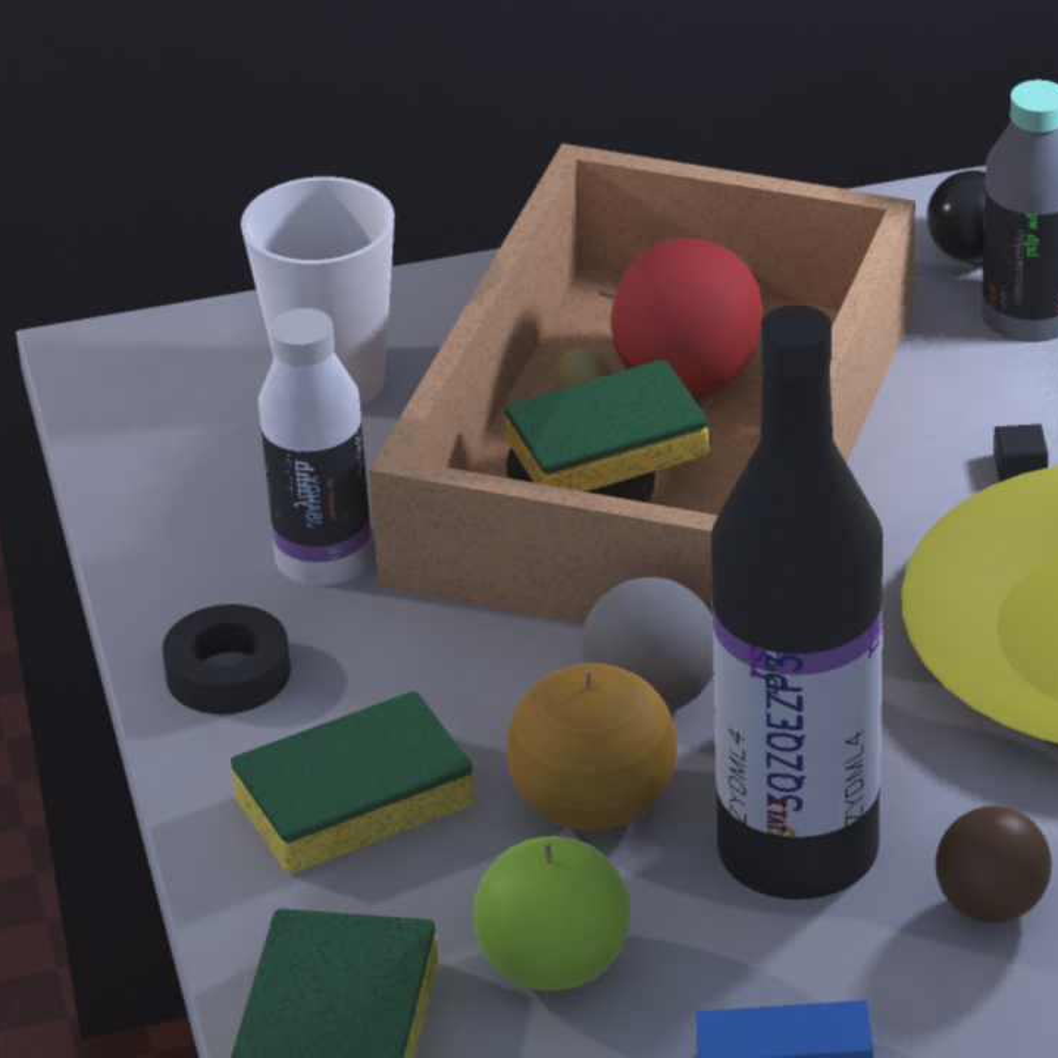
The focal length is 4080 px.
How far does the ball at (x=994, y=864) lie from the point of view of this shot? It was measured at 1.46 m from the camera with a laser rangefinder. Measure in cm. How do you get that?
Depth ≈ 146.0 cm (given)
Answer: 146.0 cm
